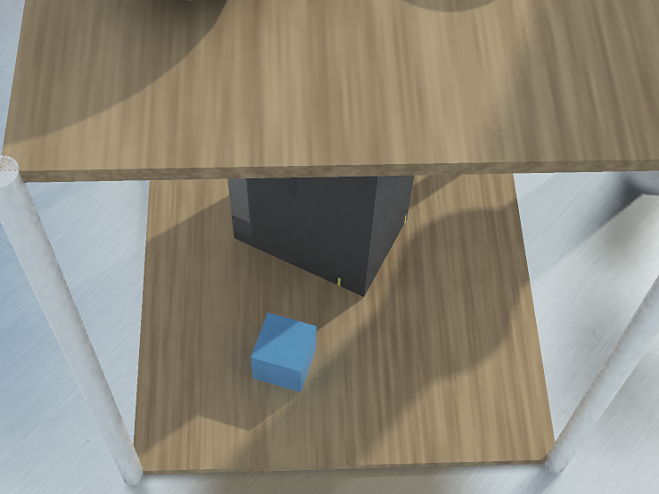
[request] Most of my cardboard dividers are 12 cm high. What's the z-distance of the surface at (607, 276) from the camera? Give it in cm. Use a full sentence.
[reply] Along the camera's viewing axis, the surface at (607, 276) is 65.8 cm out.
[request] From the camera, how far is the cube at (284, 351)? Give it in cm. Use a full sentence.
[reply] The camera sees the cube at (284, 351) at a depth of 58.6 cm.
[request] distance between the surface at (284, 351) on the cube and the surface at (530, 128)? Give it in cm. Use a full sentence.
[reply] In the real scene, the surface at (284, 351) on the cube and the surface at (530, 128) are separated by 28.3 cm, point to point.
